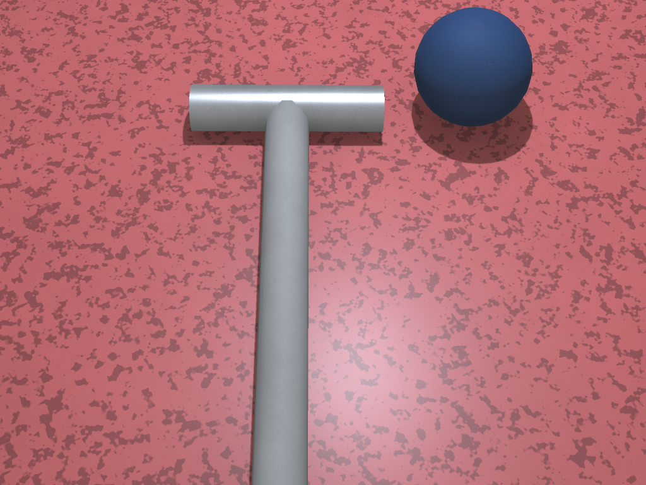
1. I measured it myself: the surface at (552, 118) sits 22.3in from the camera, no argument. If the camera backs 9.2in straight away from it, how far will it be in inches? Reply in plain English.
That would be 31.5in.
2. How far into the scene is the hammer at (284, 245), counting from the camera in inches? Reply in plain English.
The camera is 19in from the hammer at (284, 245).
